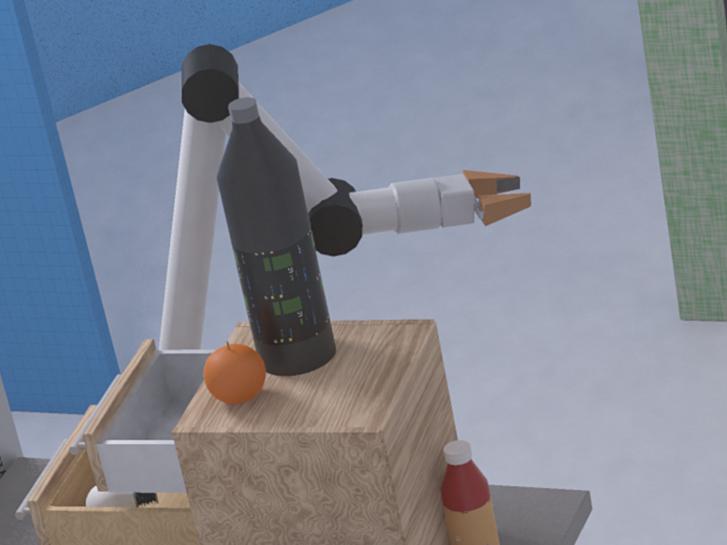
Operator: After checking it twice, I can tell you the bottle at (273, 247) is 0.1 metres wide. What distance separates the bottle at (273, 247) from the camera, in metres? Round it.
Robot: 3.3 metres
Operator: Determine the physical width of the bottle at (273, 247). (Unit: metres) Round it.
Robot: 0.1 metres
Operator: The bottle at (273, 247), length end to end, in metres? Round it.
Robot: 0.4 metres
